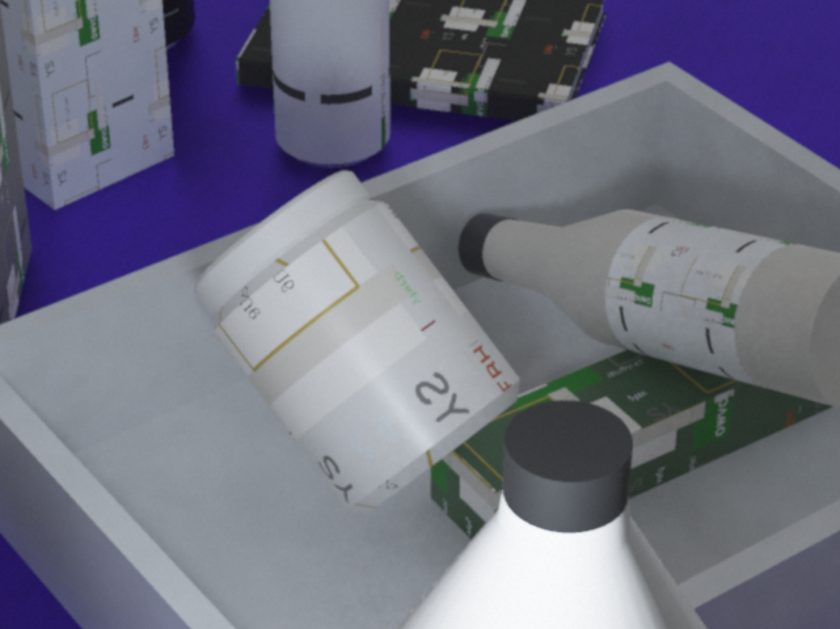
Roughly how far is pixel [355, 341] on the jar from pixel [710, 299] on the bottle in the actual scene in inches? About 6.1 in, straight-line.
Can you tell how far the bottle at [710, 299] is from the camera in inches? It's about 36.2 in away.
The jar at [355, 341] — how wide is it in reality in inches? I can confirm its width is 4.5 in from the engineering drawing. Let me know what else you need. 4.5 in wide.
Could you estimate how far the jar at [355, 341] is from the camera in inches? Depth: 34.4 in.
